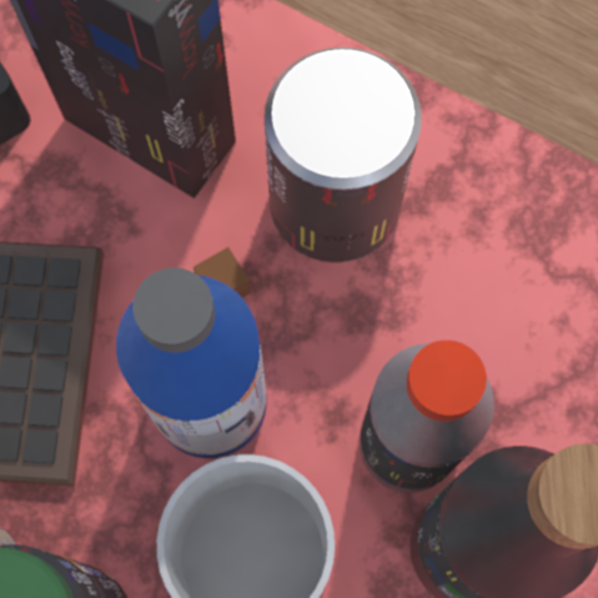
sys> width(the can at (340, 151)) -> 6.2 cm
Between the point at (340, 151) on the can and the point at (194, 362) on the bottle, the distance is 11.5 cm.
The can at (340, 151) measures 6.2 cm across.
